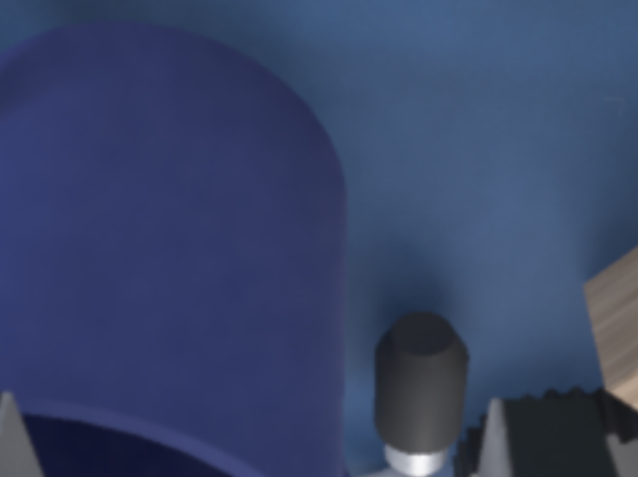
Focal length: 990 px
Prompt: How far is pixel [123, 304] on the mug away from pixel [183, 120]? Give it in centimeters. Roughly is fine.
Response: 4 cm

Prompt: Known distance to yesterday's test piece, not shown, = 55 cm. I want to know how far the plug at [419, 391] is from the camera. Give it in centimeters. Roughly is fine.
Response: 21 cm

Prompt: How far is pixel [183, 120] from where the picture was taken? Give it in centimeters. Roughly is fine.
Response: 16 cm

